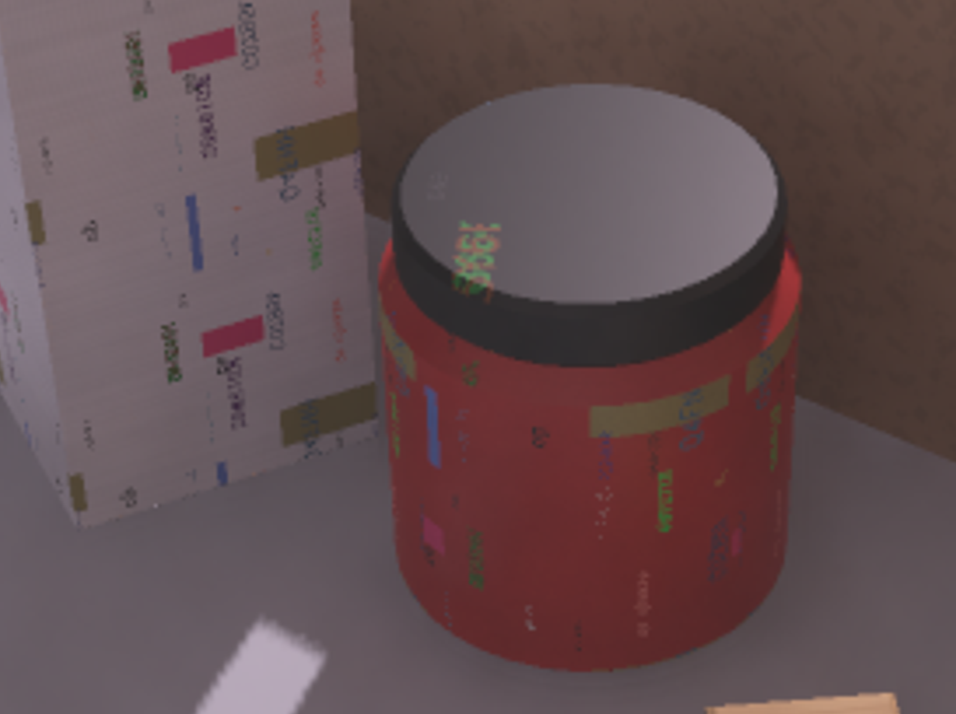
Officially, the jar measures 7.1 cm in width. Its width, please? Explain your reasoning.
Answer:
Actual size = 7.1 cm (from the question)
So the width is 7.1 cm.
